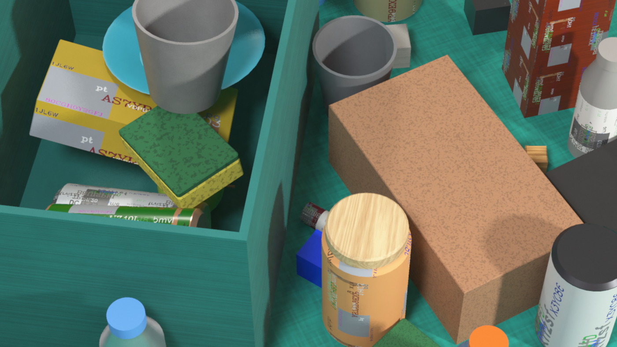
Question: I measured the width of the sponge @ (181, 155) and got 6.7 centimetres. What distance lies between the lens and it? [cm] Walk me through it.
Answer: Physical span ≈ 6.7 cm (your figure)
Edges: (152, 178), (209, 125)
Span in the image = √((209 − 152)² + (178 − 125)²) = 78 px
Focal length ≈ 1400 px
Distance from the camera = focal length × physical span / span in the image = 1400 × 6.7 / 78 = 120.3 cm
